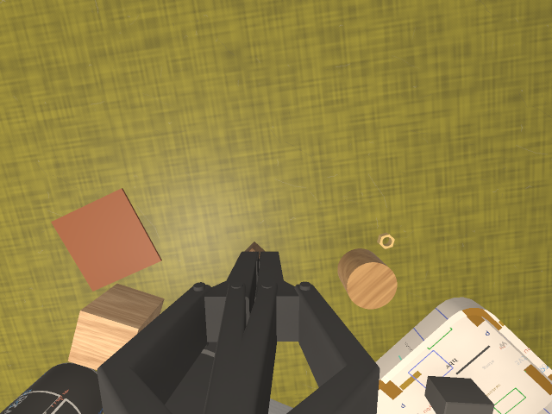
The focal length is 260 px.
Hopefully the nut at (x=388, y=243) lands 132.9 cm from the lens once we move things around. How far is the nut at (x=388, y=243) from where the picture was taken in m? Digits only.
0.25

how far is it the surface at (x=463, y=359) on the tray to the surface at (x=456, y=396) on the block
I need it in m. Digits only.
0.038

